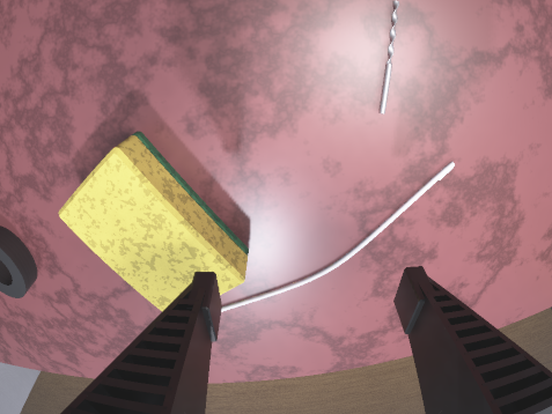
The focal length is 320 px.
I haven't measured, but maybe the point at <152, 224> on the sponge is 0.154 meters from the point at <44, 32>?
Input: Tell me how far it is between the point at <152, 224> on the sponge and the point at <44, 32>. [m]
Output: 0.123
